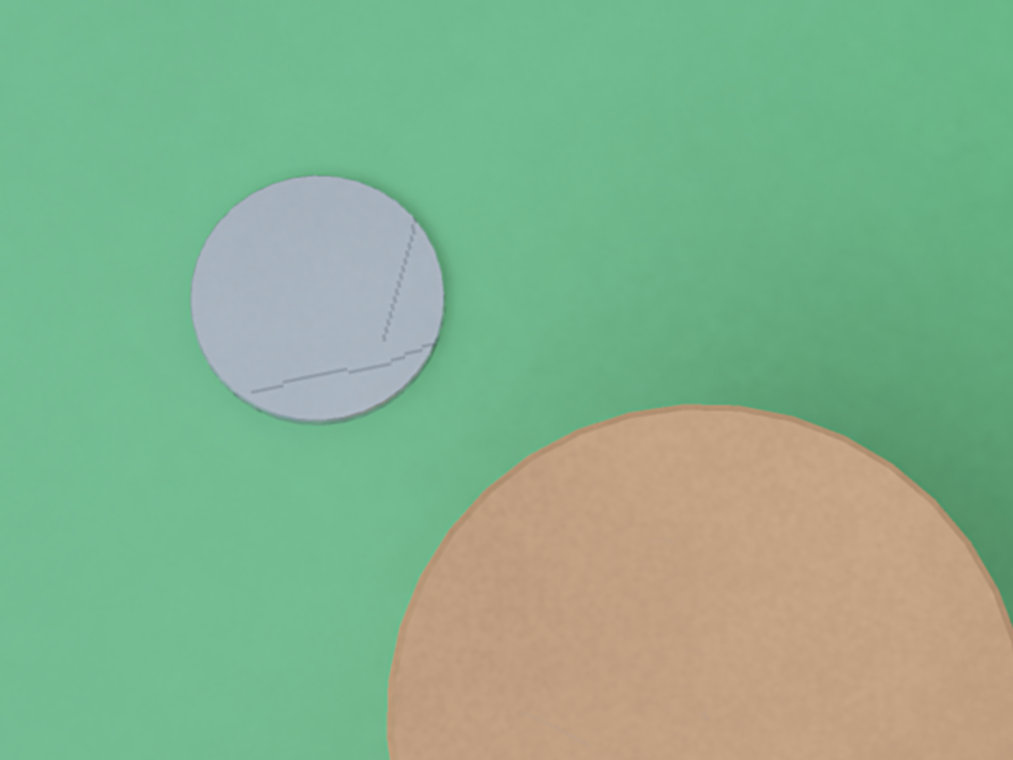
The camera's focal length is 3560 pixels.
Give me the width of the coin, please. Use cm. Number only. 2.5
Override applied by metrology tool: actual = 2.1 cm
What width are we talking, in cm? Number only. 2.1
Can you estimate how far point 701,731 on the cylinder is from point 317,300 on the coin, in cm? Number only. 7.8
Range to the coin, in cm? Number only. 29.3
